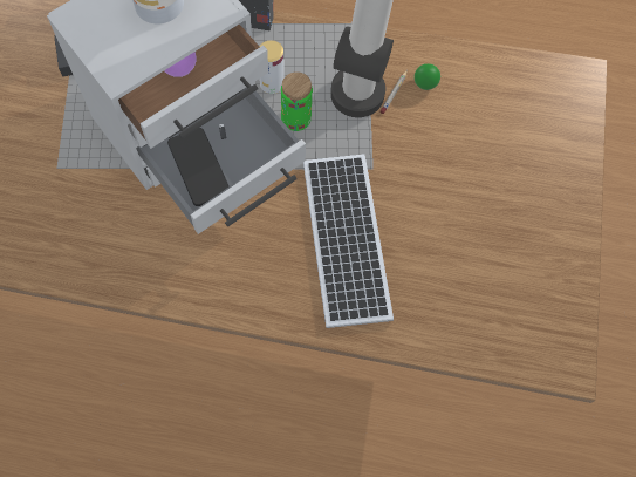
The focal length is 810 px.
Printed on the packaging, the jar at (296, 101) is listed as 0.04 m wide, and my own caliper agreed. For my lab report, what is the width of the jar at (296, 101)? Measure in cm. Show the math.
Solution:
Actual span: about 4.0 cm (from the question)
There's nothing to calculate: the width is 4.0 cm.
